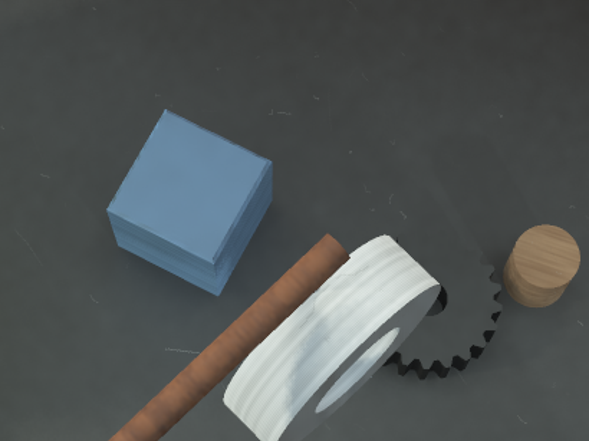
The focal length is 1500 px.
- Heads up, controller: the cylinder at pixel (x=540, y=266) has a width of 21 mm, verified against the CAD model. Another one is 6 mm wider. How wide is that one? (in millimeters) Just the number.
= 27
